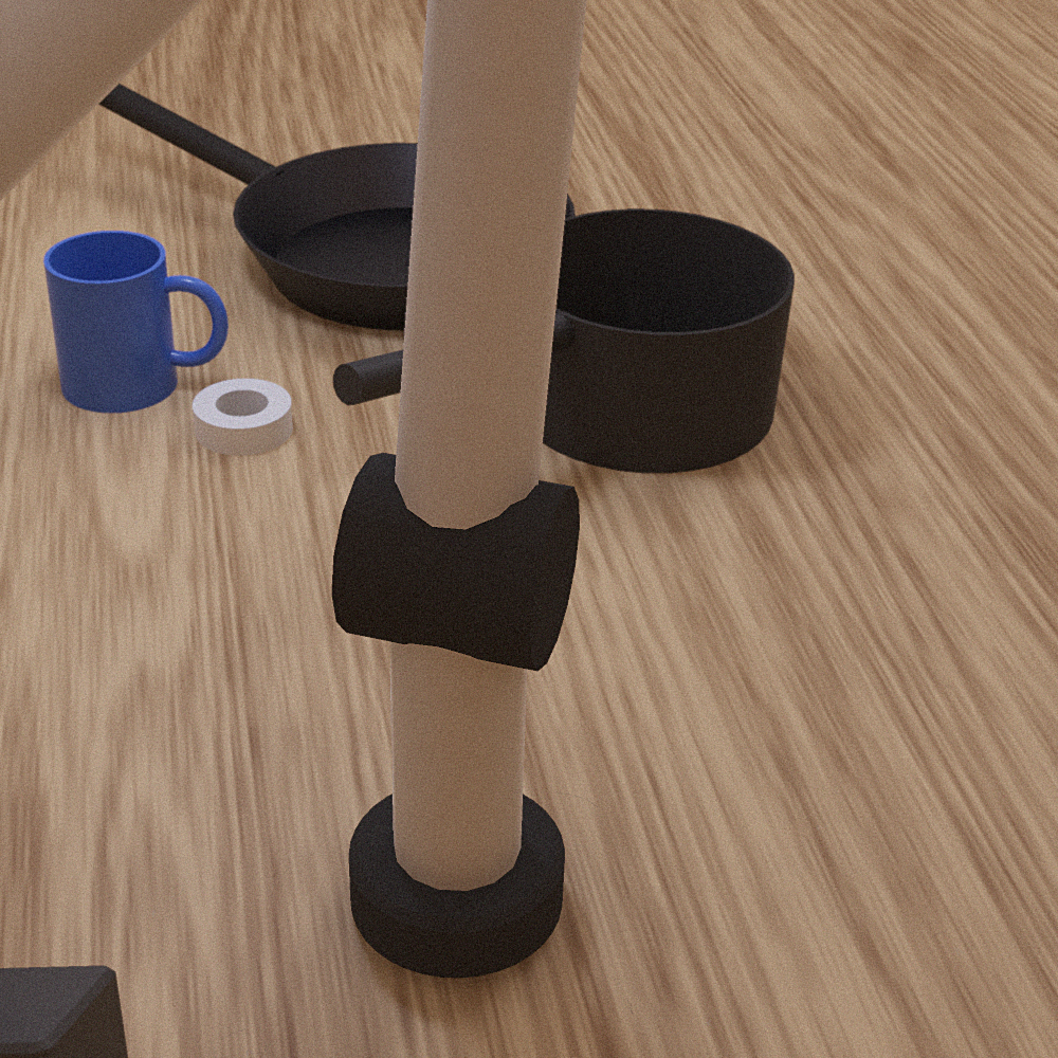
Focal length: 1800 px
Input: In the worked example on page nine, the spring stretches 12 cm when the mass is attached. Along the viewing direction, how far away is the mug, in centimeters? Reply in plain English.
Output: The range from the camera to the mug is 107.8 centimetres.
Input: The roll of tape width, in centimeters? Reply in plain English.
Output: The roll of tape has a width of 5.8 centimetres.
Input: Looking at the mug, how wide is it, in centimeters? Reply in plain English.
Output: Measured across, the mug comes to 10.4 centimetres.
